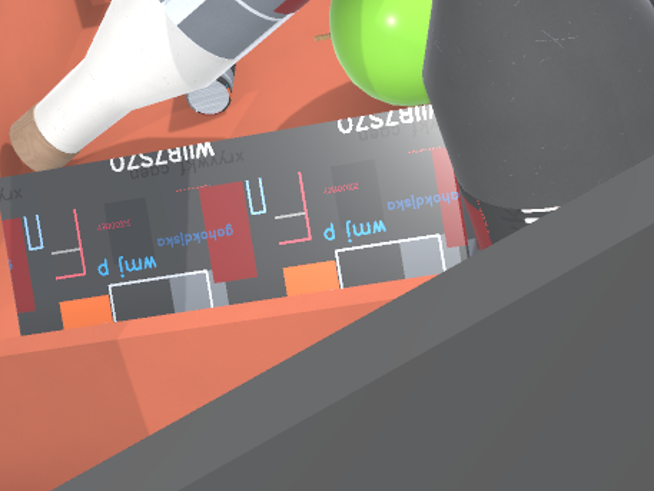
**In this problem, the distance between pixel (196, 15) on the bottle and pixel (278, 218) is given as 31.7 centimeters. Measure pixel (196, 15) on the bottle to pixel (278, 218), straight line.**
31.7 centimeters

